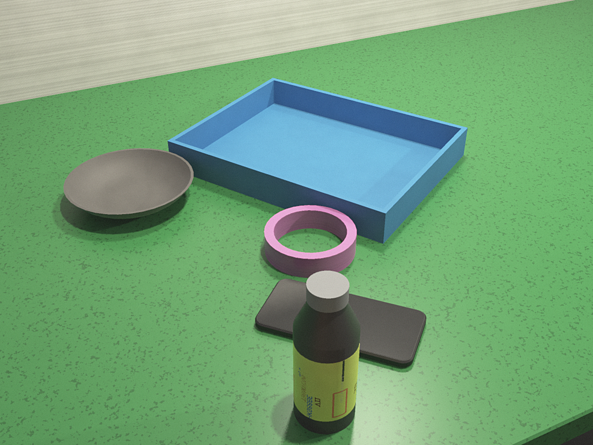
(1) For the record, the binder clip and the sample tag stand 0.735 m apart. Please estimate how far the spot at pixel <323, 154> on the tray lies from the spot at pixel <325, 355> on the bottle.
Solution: 0.445 m
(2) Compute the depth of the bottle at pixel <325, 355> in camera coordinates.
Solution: 0.488 m
